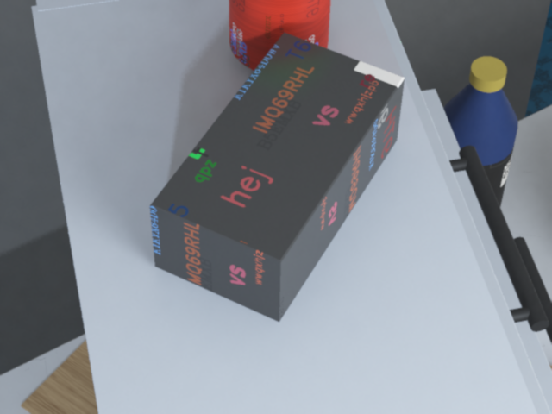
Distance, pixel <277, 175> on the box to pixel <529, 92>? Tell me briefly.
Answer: Around 126.9cm, point to point.
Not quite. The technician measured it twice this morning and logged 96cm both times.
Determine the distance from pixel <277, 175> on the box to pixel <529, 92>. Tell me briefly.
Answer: I get 96cm.
